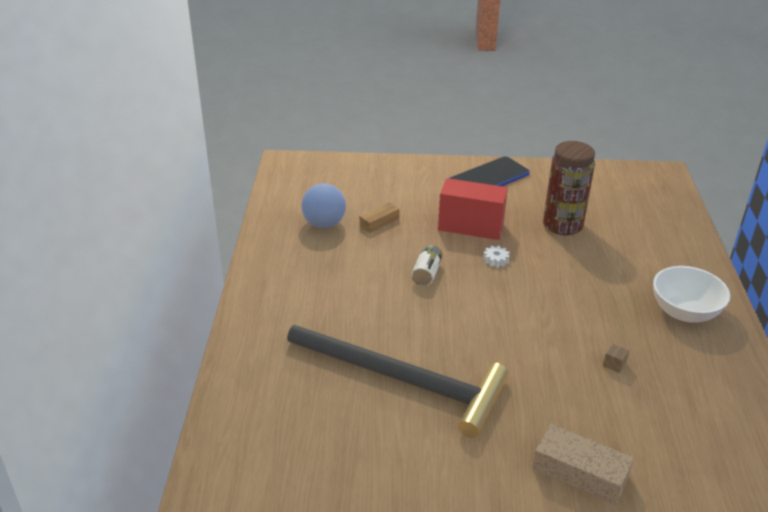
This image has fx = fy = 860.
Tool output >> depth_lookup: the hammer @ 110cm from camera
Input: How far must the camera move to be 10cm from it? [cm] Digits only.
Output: 100
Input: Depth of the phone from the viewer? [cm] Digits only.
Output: 152.2
